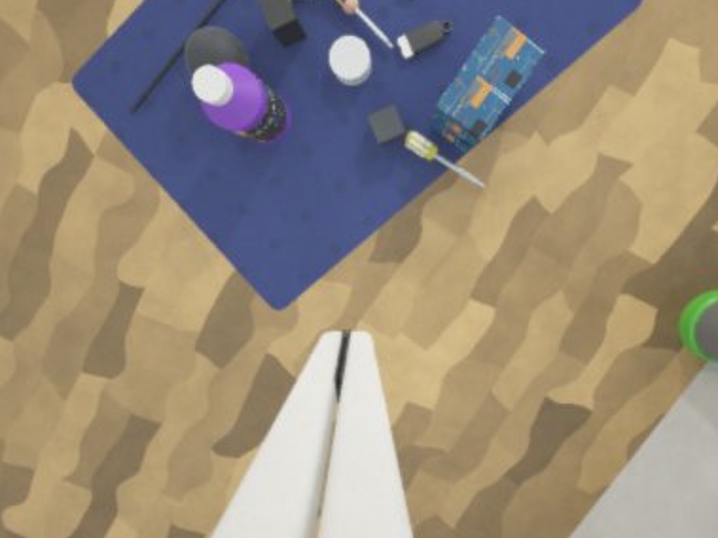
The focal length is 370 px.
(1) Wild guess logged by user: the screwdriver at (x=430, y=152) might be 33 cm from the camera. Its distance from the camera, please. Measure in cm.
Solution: Roughly 43.5 centimeters from the viewpoint.
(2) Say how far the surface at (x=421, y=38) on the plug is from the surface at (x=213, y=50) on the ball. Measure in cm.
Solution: Around 22.7 centimeters, point to point.
